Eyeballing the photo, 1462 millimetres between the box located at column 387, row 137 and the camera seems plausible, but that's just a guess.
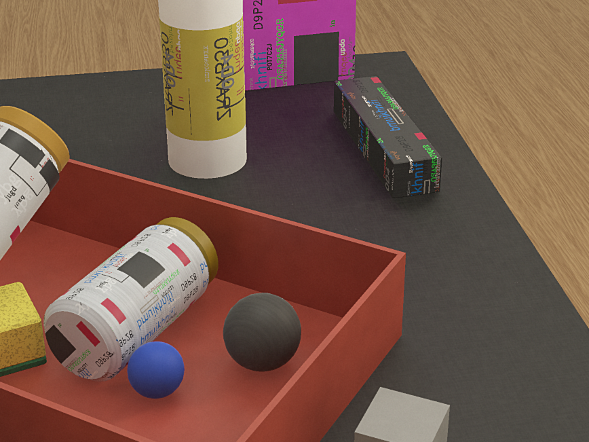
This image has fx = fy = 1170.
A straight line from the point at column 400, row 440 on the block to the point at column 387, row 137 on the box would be 433 millimetres long.
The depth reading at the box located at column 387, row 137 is 1104 millimetres.
